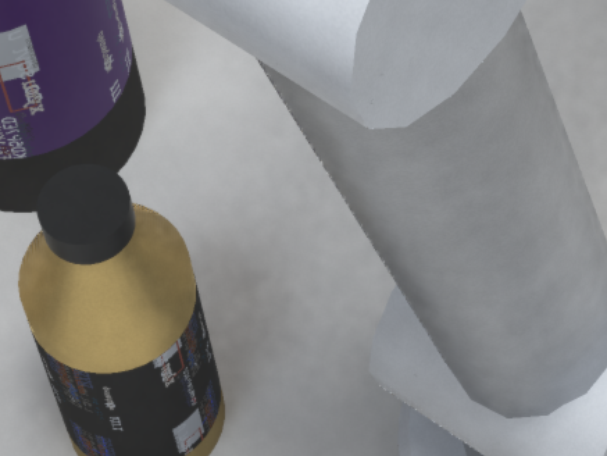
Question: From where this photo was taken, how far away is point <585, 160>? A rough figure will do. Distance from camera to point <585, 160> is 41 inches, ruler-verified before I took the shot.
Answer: 41 inches

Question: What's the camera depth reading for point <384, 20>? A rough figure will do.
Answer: 21 inches

